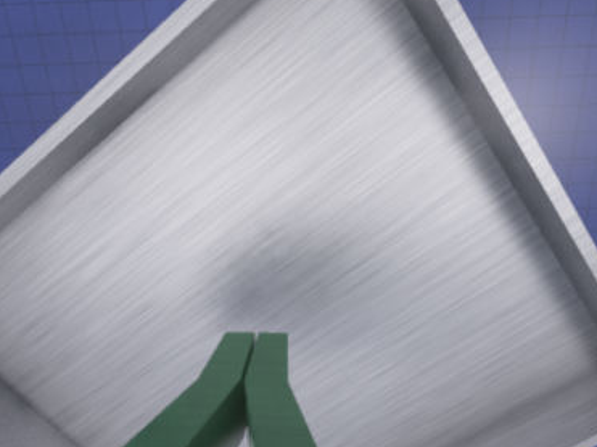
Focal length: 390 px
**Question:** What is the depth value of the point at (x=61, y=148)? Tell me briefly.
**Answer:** Close to 0.132 meters.

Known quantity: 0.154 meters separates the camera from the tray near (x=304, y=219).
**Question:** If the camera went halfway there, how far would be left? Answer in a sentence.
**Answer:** That comes to 0.077 meters.

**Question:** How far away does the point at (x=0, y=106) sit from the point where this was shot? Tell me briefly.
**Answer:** 0.154 meters.

